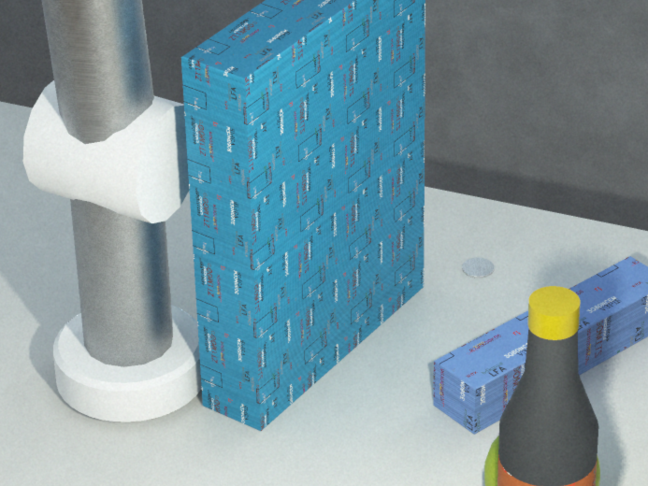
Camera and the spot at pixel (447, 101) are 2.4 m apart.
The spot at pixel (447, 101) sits 2.4 m from the camera.
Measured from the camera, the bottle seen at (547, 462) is 1.49 m away.
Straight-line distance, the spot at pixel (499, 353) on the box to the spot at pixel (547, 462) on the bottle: 0.26 m.
